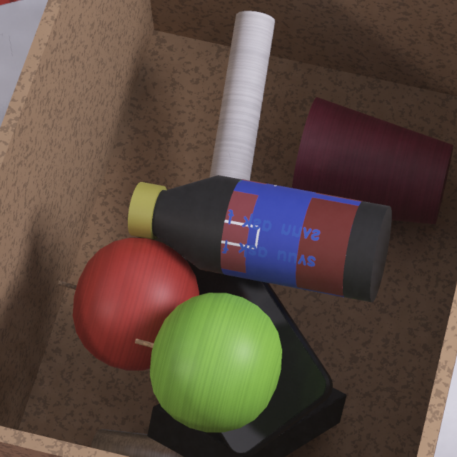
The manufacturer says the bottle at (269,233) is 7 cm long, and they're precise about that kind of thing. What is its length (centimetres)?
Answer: 7 cm end to end.
